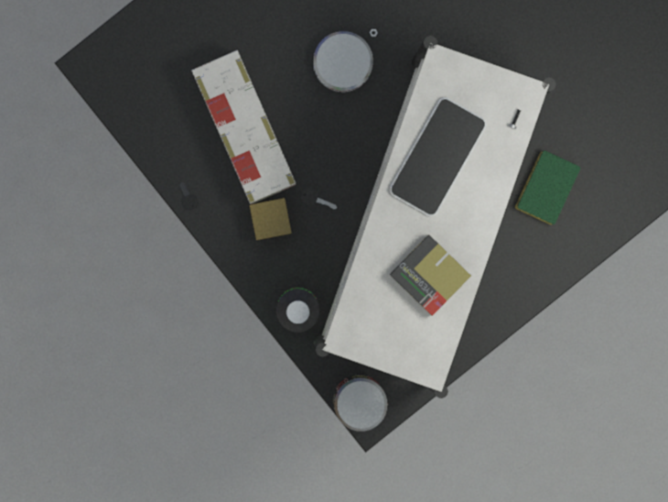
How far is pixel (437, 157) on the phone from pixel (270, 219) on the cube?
35cm

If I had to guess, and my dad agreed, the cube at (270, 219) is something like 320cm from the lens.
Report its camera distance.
325cm

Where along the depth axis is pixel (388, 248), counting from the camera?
300cm

